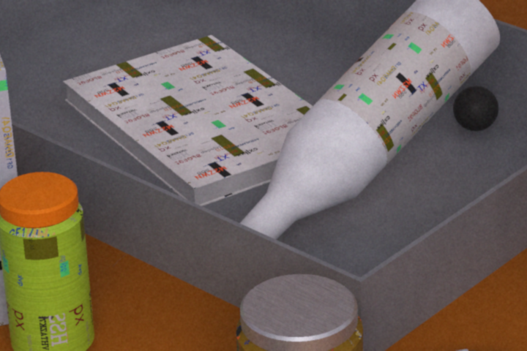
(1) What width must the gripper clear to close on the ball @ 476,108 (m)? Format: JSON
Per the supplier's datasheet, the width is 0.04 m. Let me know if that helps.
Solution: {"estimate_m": 0.04}
